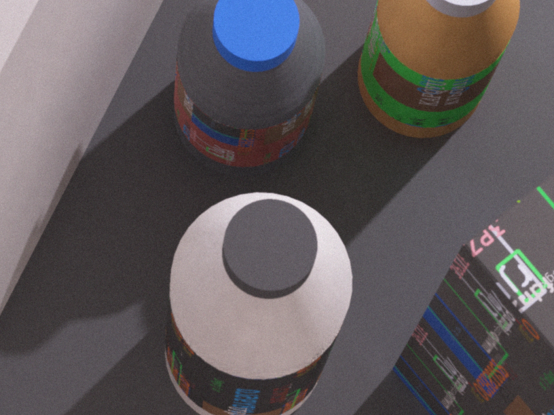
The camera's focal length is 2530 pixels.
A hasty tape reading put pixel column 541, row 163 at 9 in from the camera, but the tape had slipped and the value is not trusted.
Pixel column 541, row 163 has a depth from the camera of 39 in.
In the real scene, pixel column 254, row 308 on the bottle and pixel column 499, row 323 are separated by 3 in, point to point.
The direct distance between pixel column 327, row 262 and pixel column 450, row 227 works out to 6 in.
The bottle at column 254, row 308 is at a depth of 32 in.
